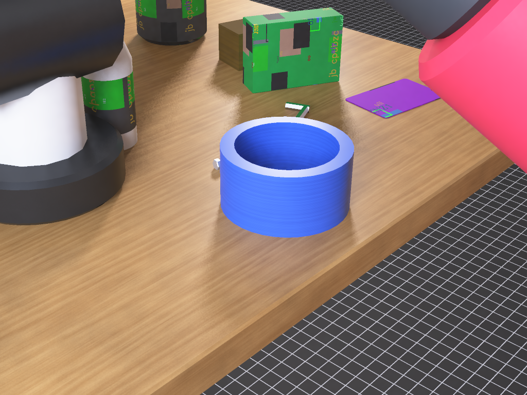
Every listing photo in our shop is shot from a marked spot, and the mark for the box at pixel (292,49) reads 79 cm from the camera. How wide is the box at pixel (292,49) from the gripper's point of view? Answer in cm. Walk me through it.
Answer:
Distance = 79.0 cm (your figure)
Opposite edges: (243, 55), (341, 45)
Apparent size = √((341 − 243)² + (55 − 45)²) = 99 px
Focal length ≈ 820 px
Actual size = distance × apparent size / focal length = 79.0 × 99 / 820 = 9.5 cm
